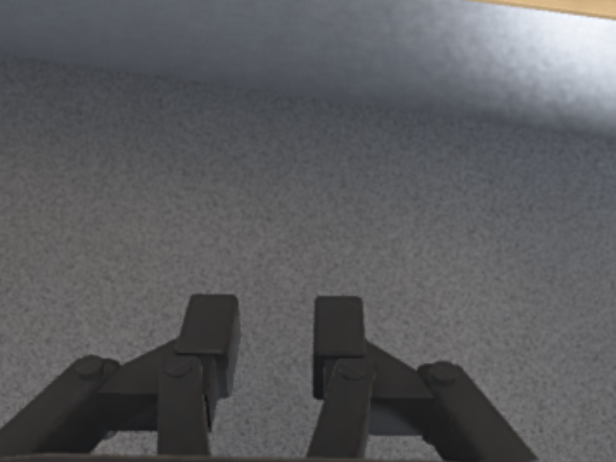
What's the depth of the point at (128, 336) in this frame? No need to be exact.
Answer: approx. 23 in
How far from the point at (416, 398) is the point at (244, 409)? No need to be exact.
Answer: approx. 17 in
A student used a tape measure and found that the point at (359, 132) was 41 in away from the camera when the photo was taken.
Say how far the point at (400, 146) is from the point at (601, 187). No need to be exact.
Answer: approx. 12 in
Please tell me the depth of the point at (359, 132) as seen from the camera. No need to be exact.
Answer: 41 in
